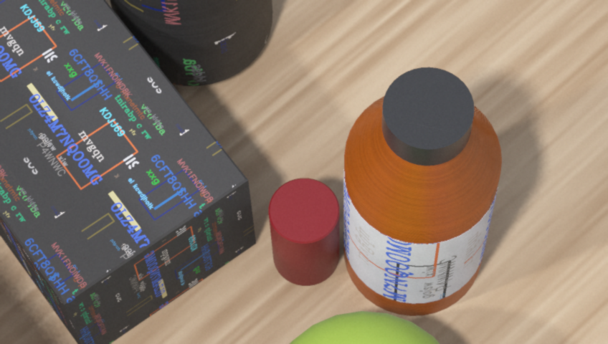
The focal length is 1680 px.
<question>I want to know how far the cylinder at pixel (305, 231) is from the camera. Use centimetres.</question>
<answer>approximately 61.9 cm</answer>
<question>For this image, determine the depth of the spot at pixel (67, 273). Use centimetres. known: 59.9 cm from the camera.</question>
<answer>59.9 cm</answer>
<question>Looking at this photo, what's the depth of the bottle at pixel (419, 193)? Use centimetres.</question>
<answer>approximately 56.7 cm</answer>
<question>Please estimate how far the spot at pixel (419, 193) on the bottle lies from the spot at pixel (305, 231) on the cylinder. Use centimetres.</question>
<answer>approximately 7 cm</answer>
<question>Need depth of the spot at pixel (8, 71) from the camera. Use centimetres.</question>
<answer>approximately 63.3 cm</answer>
